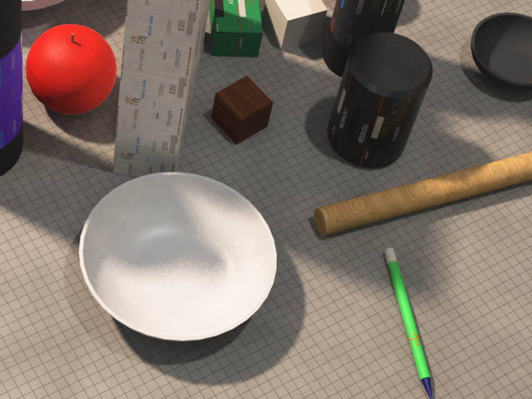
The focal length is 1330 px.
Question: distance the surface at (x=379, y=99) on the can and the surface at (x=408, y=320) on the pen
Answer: ~18.9 cm

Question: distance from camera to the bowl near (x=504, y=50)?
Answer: ~131 cm

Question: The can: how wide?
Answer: ~7.3 cm

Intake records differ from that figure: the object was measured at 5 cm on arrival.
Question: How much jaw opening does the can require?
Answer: 5 cm

